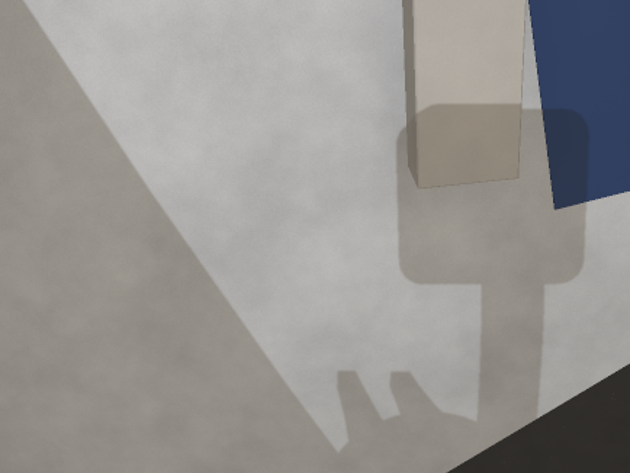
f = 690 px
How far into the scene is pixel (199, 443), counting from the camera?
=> 442 millimeters
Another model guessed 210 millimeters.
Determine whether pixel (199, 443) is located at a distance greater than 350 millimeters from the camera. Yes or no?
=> yes
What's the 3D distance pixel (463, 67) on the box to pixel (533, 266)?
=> 136 millimeters
